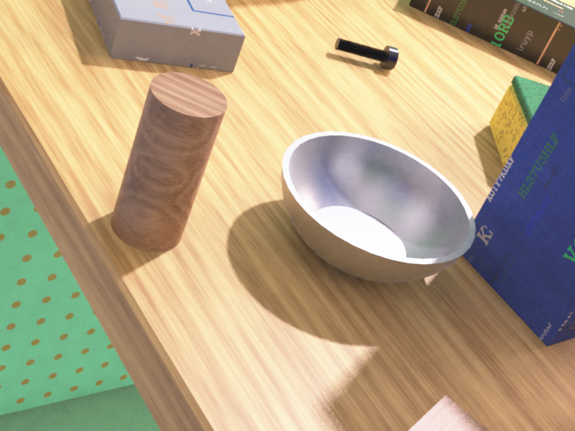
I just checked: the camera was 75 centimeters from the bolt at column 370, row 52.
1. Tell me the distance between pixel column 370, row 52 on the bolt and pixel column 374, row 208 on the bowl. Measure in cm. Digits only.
21
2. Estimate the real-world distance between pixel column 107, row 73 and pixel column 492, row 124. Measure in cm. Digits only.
30
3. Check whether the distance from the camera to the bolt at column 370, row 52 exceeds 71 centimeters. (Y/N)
Y
